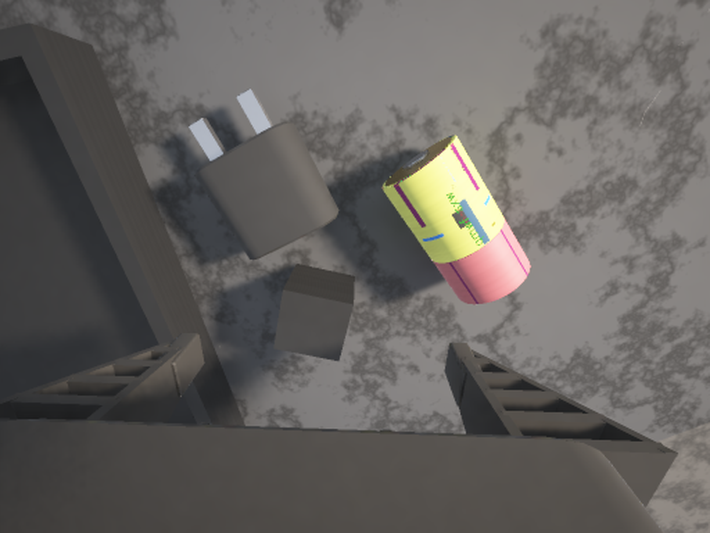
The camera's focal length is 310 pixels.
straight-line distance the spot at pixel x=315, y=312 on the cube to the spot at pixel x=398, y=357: 0.07m
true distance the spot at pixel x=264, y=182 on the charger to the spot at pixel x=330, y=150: 0.04m
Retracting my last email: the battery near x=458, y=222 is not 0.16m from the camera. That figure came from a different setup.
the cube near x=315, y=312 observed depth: 0.13m
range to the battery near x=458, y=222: 0.11m
